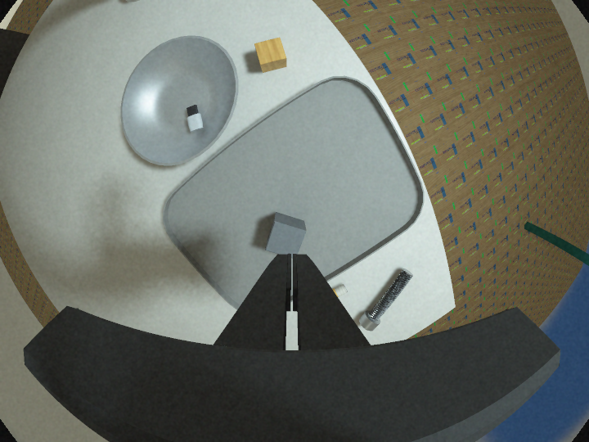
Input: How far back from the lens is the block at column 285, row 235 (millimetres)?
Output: 234 millimetres
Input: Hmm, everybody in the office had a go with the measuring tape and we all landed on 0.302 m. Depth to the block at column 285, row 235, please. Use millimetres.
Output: 302 millimetres
